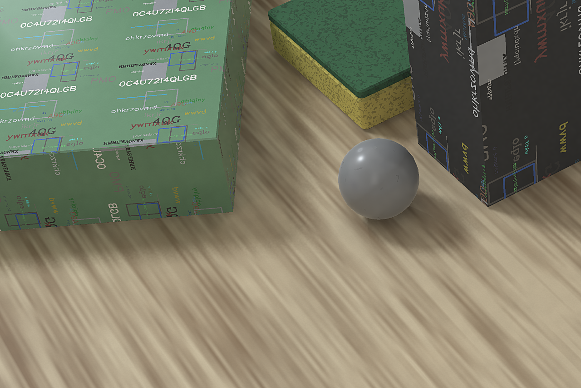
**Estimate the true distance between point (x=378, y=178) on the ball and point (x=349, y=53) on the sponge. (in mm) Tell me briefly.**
They're about 122 mm apart.

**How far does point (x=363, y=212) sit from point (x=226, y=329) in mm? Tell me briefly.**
Around 96 mm, point to point.

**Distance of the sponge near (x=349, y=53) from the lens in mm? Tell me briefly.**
The camera is 862 mm from the sponge near (x=349, y=53).

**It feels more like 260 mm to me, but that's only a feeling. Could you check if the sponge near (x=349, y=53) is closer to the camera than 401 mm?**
no

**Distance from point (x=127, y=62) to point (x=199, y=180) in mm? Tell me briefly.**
91 mm or so.

